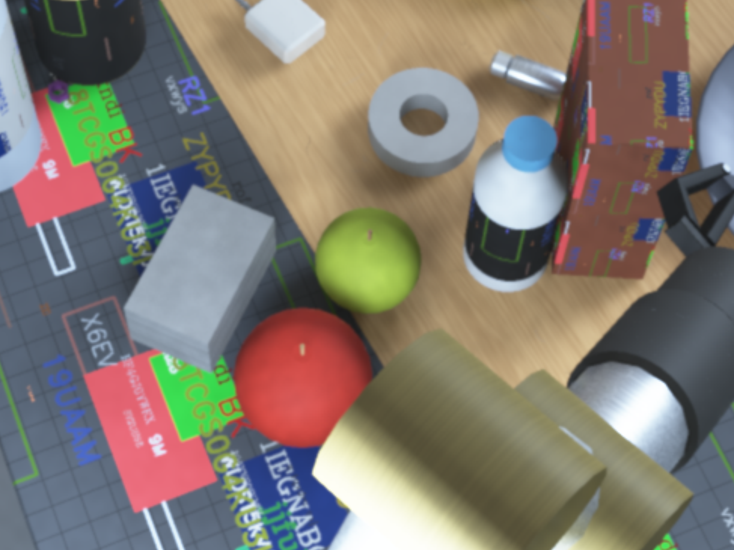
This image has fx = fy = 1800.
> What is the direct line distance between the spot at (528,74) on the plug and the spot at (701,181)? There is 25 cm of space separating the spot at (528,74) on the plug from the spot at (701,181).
25 cm.
